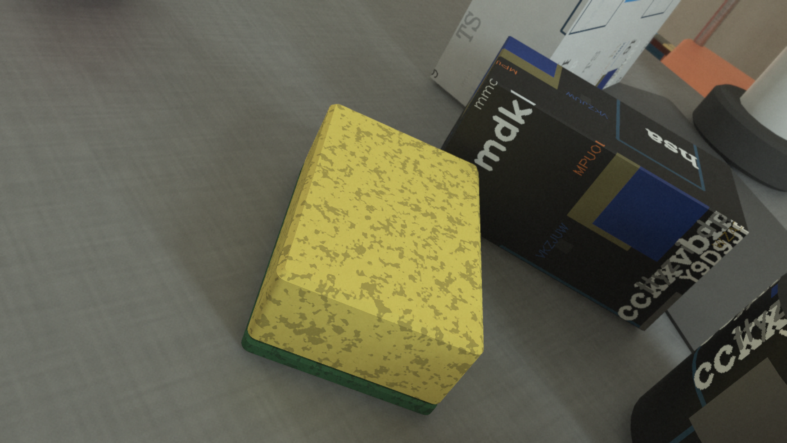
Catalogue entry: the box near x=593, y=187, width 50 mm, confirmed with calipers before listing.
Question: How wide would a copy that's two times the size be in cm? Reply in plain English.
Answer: It works out to 10 cm.

